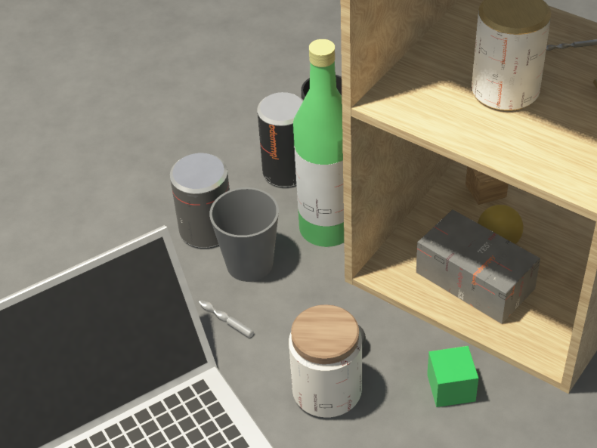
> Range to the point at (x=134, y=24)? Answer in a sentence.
It's about 1.88 m away.
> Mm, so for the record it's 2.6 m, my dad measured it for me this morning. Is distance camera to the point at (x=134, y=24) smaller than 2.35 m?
Nope
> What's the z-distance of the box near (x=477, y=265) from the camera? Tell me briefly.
Depth: 1.94 m.
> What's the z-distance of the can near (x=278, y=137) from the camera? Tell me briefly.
2.12 m from the camera.
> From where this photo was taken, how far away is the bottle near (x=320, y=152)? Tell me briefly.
Depth: 1.94 m.
